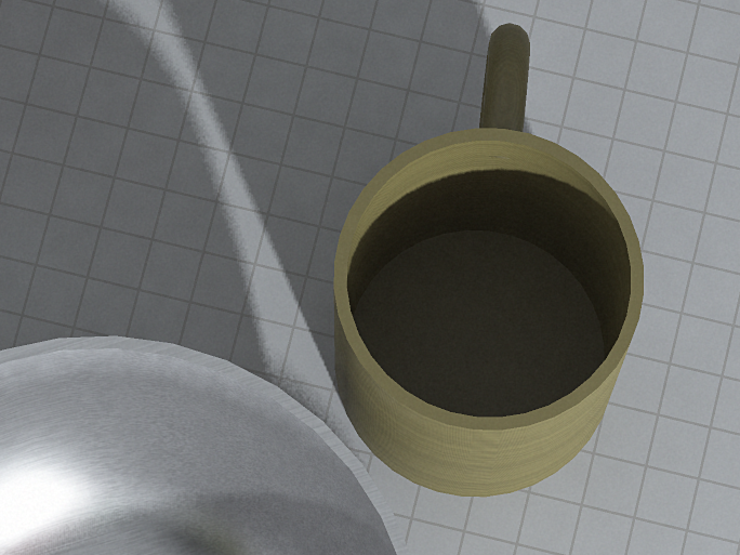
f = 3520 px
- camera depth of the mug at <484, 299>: 898 millimeters
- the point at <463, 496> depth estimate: 889 millimeters
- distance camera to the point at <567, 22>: 919 millimeters
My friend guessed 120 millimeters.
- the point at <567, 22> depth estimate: 919 millimeters
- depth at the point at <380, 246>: 872 millimeters
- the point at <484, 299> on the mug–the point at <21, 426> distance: 124 millimeters
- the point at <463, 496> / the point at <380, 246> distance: 69 millimeters
